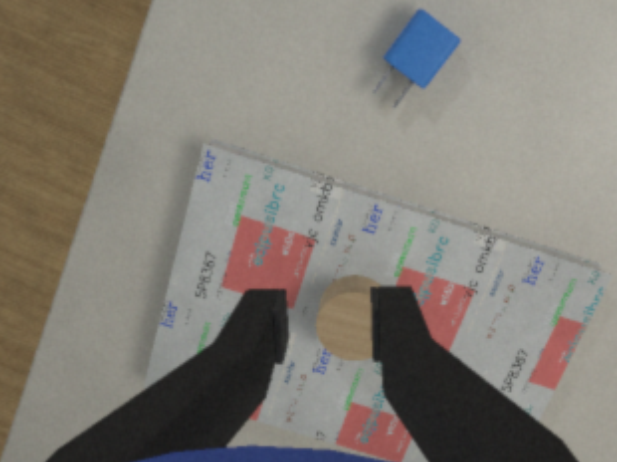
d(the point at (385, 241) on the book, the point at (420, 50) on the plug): 4 in
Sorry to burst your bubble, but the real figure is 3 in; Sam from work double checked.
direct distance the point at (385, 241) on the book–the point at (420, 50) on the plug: 3 in
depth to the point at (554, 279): 8 in
